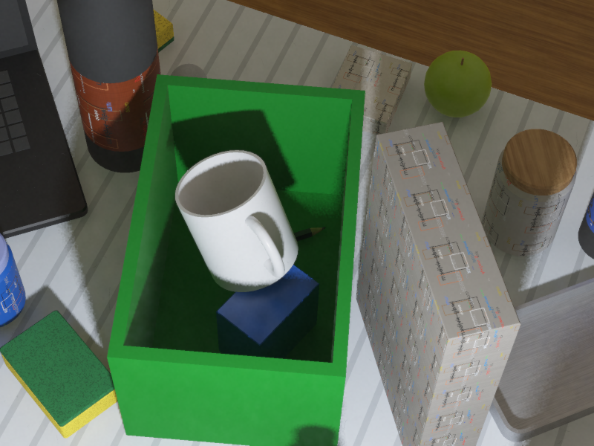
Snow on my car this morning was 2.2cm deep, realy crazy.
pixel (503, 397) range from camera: 123.4cm.
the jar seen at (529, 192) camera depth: 122.1cm.
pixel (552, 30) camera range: 234.9cm.
